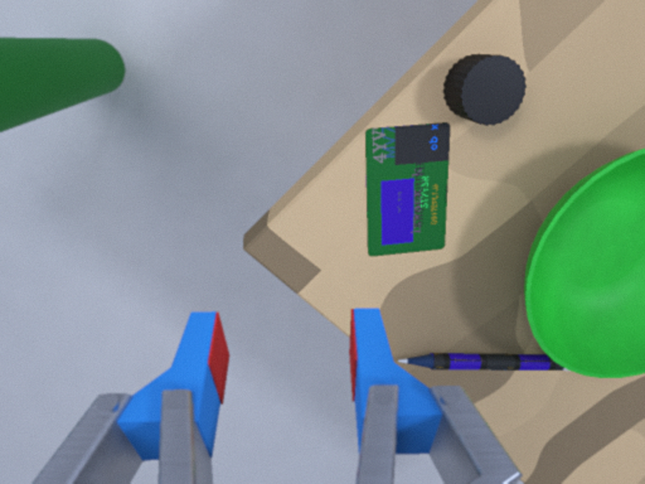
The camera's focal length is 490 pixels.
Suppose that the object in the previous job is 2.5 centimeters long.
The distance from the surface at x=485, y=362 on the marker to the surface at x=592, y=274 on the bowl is 10.1 centimeters.
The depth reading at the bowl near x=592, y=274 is 35.7 centimeters.
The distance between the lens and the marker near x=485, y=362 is 36.6 centimeters.
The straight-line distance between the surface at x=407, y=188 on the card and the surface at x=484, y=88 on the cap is 7.6 centimeters.
